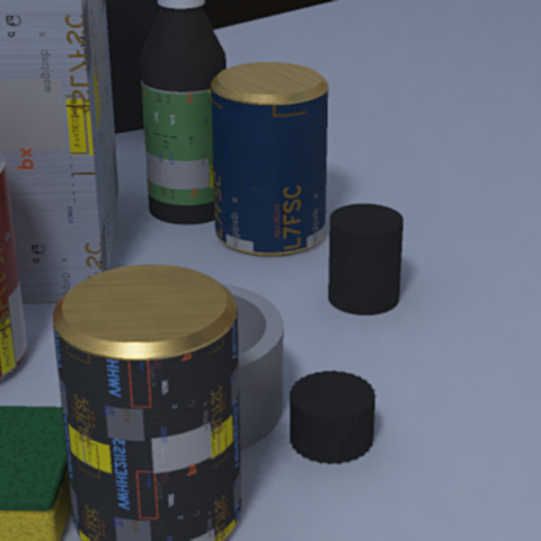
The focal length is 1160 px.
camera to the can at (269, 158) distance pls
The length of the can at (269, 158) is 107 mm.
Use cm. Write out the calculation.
Real span ≈ 10.7 cm, as given
Edges: (269, 62), (269, 256)
Span in the image = 256 - 62 = 194 px
Depth = focal length · real span / span in the image = 1160 · 10.7 / 194 = 64.0 cm
